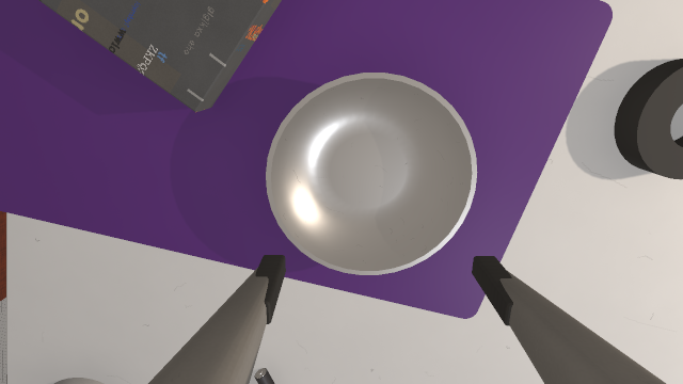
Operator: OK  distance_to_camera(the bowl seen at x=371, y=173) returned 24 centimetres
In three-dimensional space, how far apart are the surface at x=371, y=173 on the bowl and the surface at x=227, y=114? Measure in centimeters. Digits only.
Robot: 9.7
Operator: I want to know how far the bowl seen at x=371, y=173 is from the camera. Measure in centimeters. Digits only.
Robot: 24
